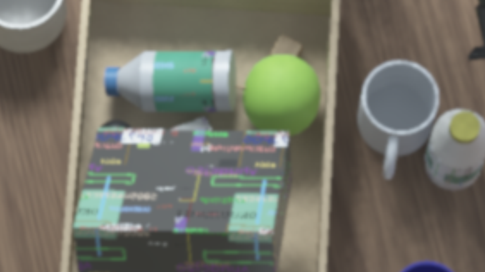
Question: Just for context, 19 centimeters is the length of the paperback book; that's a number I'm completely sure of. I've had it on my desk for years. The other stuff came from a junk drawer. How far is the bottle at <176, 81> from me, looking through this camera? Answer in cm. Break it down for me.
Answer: Actual size ≈ 13.6 cm
Edge pixels: (105, 81), (236, 81)
Apparent size = 236 - 105 = 131 px
Focal length ≈ 2940 px
Distance = focal length × actual size / apparent size = 2940 × 13.6 / 131 = 305.2 cm
